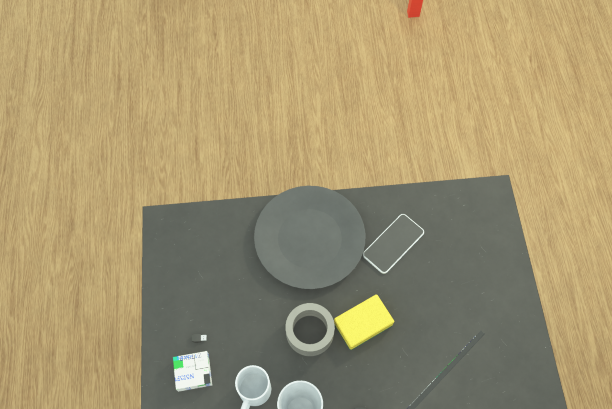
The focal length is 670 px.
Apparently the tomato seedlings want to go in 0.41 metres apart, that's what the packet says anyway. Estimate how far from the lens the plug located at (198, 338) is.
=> The camera is 1.49 metres from the plug located at (198, 338).
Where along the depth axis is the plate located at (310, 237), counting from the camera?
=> 1.6 metres or so.
